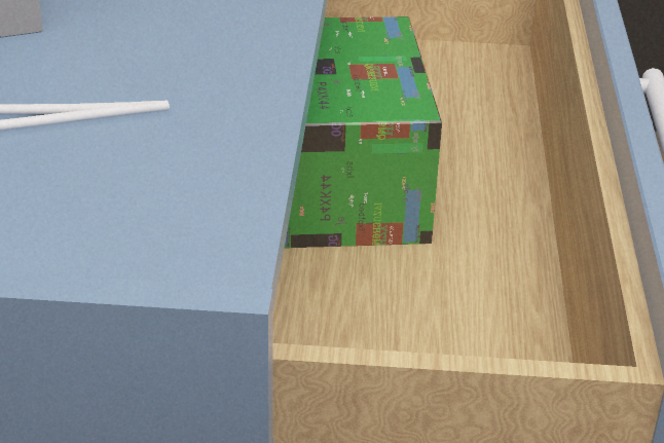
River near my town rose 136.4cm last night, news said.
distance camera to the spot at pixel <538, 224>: 63.4cm.
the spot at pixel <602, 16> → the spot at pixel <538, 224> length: 11.3cm.
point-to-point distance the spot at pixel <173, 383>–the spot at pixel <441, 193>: 29.3cm.
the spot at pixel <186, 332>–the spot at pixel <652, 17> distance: 266.8cm.
